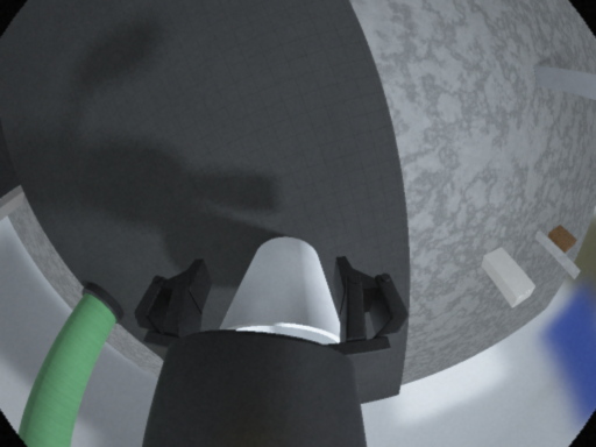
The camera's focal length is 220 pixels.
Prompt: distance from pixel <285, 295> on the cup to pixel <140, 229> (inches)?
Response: approximately 6.7 in

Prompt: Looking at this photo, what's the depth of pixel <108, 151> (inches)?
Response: approximately 5.5 in

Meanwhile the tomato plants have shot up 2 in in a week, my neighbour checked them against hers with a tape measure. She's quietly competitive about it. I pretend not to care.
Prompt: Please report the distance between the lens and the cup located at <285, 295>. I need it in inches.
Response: approximately 4.7 in

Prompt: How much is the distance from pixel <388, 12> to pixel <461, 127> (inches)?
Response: approximately 27.9 in

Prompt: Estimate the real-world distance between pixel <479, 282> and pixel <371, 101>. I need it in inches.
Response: approximately 89.1 in

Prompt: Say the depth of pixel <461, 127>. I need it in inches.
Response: approximately 34.4 in

